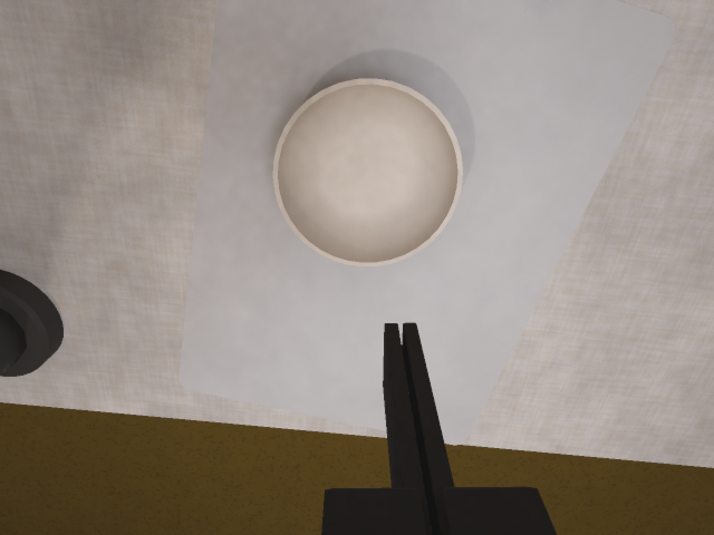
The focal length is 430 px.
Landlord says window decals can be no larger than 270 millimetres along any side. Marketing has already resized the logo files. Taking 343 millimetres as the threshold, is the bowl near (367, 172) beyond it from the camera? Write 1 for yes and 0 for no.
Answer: 0
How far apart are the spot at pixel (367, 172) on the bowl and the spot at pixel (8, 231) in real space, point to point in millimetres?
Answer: 265 millimetres
